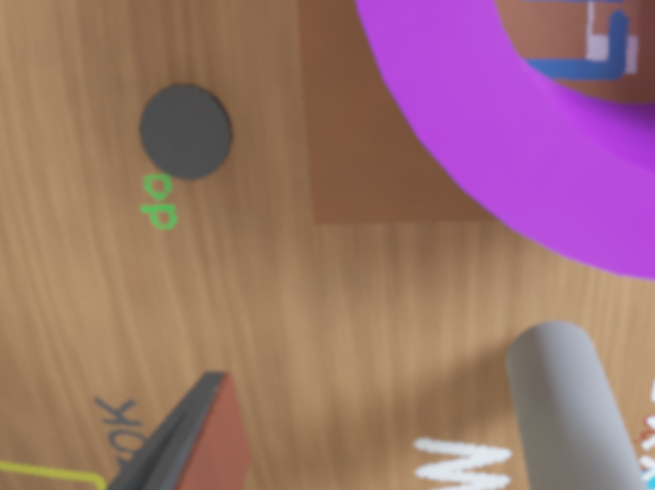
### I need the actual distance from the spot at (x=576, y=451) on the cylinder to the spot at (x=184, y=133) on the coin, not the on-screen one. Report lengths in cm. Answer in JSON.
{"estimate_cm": 10.3}

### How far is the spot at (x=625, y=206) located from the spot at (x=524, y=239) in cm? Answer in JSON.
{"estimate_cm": 5.6}

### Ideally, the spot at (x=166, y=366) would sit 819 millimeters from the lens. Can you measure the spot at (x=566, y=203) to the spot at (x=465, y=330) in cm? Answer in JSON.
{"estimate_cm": 7.3}

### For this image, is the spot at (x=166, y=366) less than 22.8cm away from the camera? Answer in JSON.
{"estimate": true}

